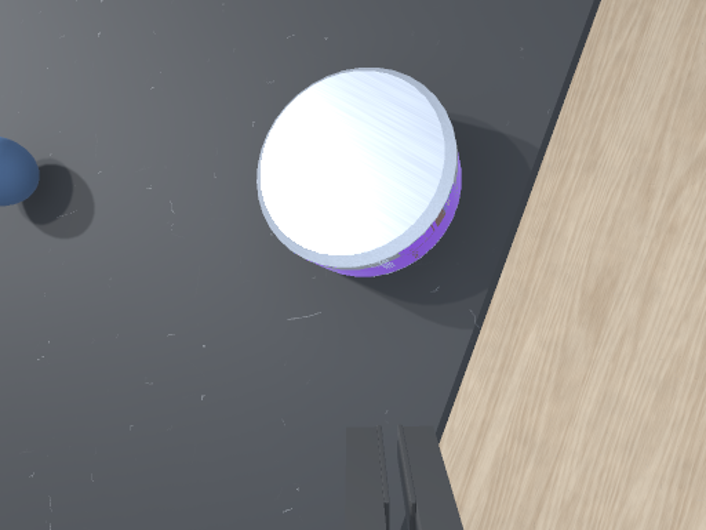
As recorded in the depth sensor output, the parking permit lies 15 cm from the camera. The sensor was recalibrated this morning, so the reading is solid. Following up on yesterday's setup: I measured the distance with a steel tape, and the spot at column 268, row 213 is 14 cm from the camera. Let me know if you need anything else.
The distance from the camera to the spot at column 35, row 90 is 22.5 cm.
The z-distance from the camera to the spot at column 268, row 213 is 14 cm.
